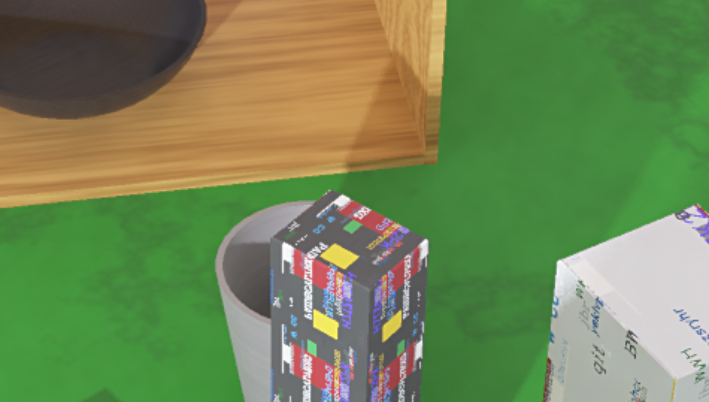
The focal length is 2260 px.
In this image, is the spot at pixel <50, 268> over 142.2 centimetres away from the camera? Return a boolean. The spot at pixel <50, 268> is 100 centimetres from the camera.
False
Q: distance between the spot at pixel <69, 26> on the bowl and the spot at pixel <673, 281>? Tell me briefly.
Straight line: 47.1 centimetres.
